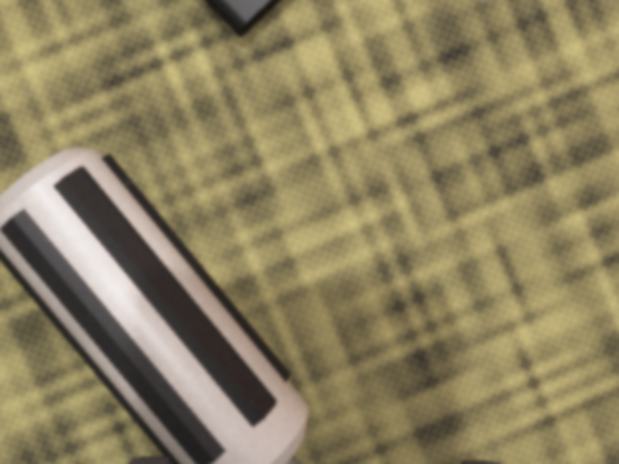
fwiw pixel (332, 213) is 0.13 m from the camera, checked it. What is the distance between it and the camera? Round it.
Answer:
0.13 m
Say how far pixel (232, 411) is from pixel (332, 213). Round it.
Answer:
0.04 m
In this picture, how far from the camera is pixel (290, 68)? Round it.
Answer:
0.13 m
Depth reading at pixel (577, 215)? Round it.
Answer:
0.13 m
